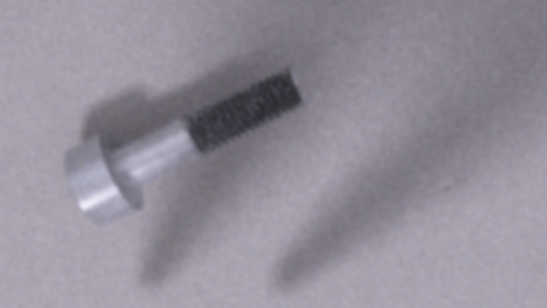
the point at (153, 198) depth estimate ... 16cm
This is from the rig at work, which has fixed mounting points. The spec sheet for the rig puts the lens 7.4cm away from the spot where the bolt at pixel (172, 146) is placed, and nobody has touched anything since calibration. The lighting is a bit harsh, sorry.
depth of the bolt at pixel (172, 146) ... 7.4cm
